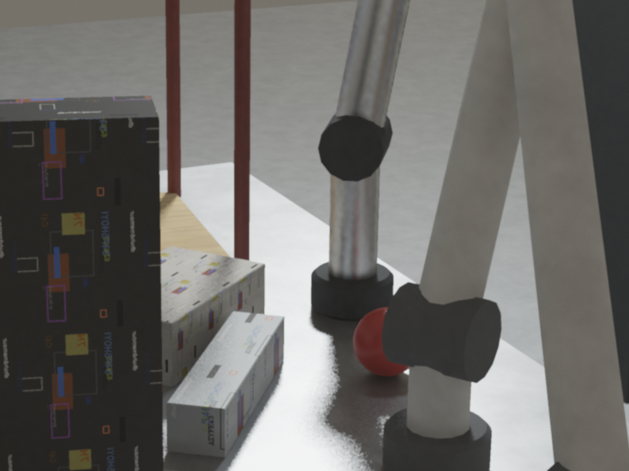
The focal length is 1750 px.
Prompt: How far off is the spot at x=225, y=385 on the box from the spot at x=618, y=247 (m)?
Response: 2

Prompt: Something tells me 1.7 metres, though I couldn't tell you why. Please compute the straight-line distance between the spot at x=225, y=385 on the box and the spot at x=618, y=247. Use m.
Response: 2

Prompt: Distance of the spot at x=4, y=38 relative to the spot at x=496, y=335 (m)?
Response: 5.1

